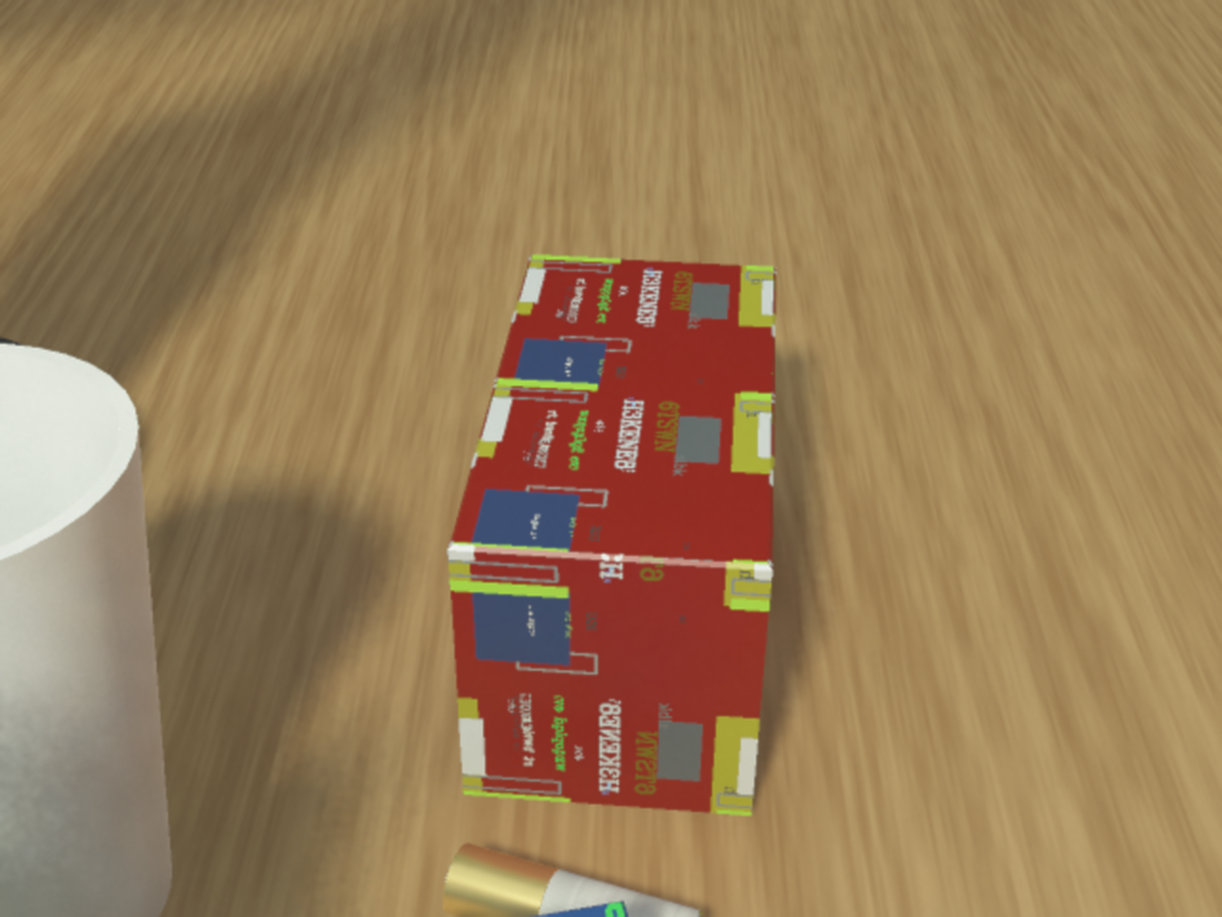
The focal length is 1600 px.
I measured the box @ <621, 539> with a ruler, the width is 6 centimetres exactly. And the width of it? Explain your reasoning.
Real size ≈ 6.0 cm (as stated)
So the width is 6.0 cm.
